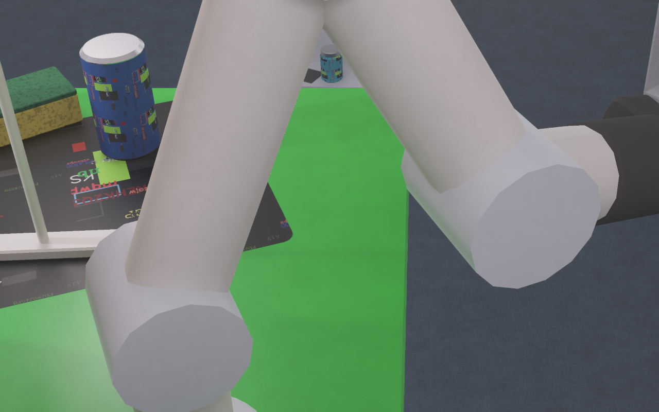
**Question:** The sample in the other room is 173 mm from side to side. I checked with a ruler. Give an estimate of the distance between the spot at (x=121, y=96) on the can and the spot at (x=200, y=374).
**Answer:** Somewhere around 484 mm.

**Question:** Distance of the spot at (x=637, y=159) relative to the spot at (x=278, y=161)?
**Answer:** I get 486 mm.

